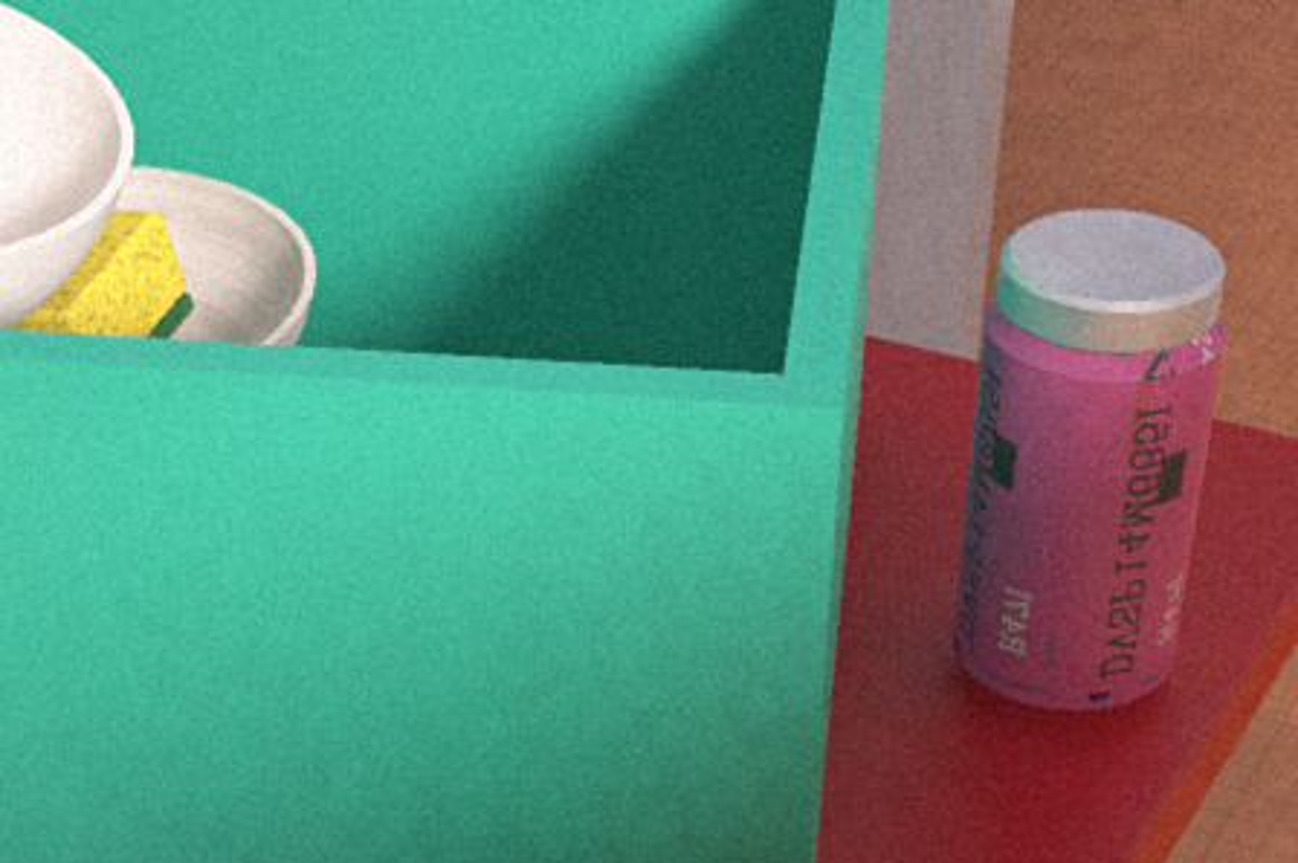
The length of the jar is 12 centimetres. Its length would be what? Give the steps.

Physical size = 12.0 cm (given)
So the length is 12.0 cm.
